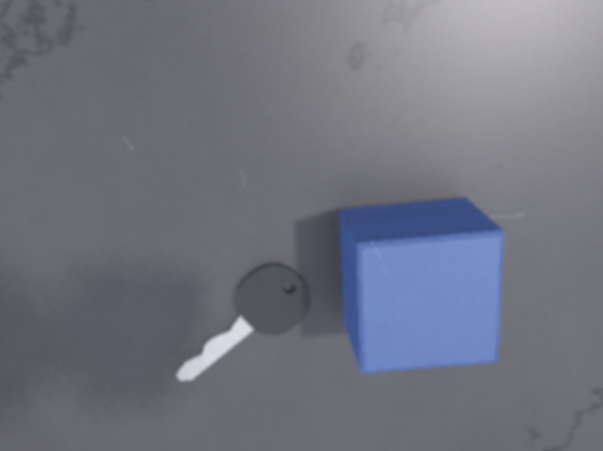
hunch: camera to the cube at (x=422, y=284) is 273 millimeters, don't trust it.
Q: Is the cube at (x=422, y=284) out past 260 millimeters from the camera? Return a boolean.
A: False
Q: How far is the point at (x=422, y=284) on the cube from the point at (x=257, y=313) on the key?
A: 64 millimeters
